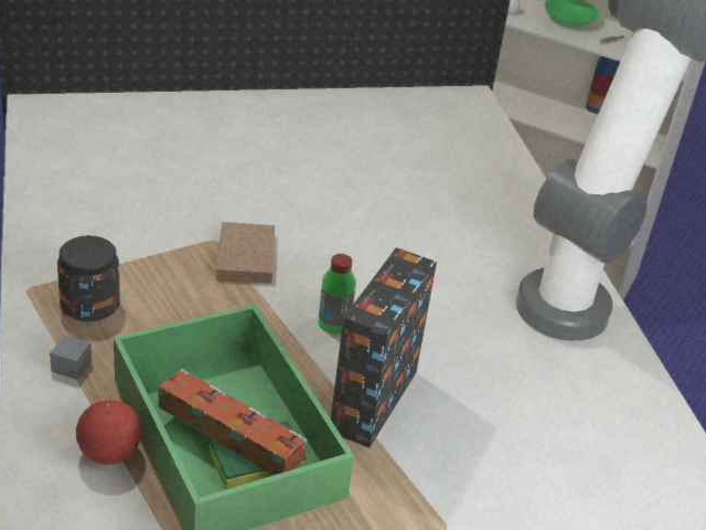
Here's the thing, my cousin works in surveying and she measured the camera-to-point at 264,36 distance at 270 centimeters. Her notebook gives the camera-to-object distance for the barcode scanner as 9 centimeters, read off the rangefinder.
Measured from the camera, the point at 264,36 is 270 centimeters away.
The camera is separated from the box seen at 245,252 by 221 centimeters.
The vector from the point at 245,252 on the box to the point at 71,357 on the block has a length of 44 centimeters.
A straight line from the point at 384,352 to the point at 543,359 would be 46 centimeters long.
